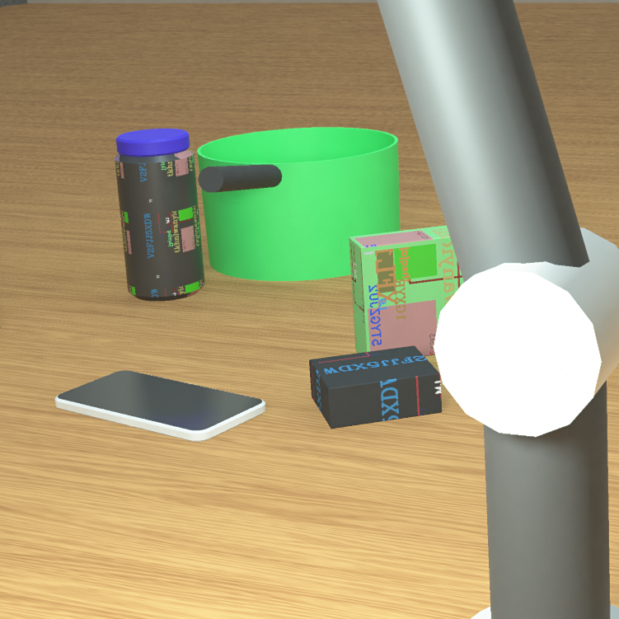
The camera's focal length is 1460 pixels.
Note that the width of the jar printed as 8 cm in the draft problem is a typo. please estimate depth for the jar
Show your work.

Physical size ≈ 6.9 cm
Edges: (120, 218), (198, 211)
Size in pixels = √((198 - 120)² + (218 - 211)²) = 78 px
Distance = focal length · physical size / size in pixels = 1460 · 6.9 / 78 = 129.2 cm
